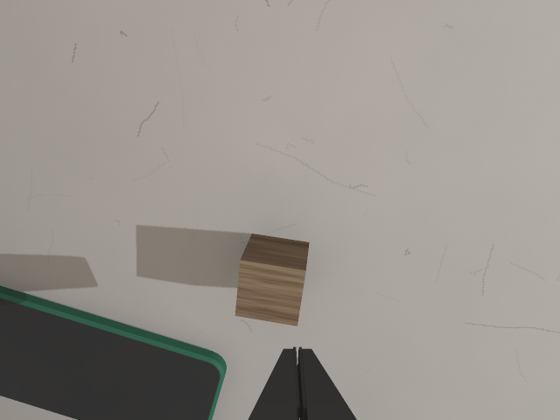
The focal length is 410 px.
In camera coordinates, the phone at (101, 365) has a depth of 218 mm.
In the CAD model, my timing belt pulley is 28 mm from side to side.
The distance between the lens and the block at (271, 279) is 167 mm.
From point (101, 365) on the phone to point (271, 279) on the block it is 118 mm.
